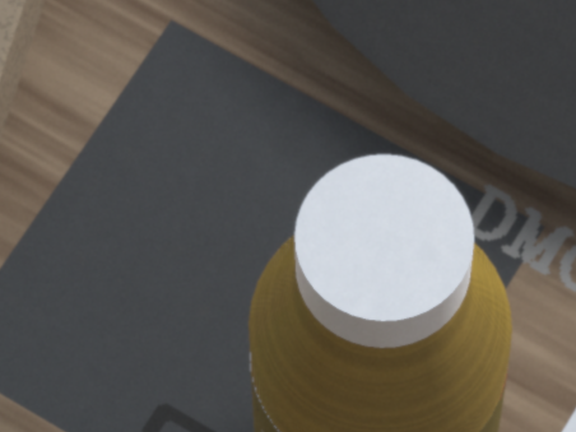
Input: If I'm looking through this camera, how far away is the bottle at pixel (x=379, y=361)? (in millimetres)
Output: 581 millimetres
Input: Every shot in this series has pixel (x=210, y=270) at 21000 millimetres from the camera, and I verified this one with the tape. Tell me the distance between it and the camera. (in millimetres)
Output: Roughly 718 millimetres. The 21000 millimetres figure must have the wrong number or unit.
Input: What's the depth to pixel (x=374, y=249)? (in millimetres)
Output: 567 millimetres
